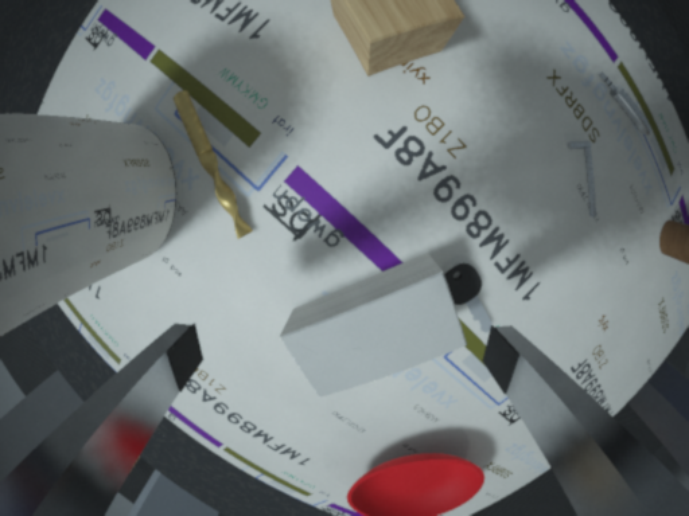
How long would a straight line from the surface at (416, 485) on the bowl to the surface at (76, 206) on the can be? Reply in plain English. It comes to 0.259 metres.
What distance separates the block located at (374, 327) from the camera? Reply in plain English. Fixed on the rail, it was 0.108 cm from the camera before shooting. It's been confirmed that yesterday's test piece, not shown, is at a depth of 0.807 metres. 0.108 cm can't be right. It looks like about 0.108 metres.
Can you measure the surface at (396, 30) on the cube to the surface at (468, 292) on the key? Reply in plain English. 0.112 metres or so.
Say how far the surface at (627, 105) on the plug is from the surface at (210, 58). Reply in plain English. Approximately 0.217 metres.
